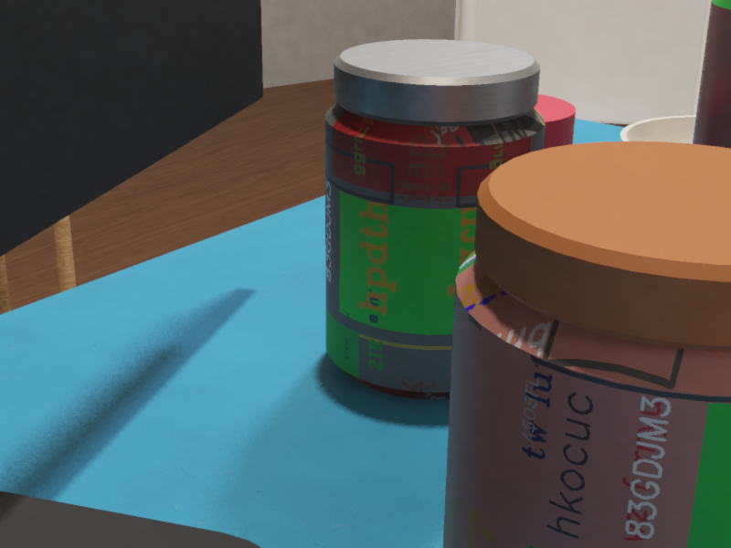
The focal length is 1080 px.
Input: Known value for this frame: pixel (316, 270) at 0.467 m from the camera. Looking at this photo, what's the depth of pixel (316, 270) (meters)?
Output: The answer is 0.467 m.
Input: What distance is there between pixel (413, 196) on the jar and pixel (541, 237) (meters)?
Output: 0.151 m
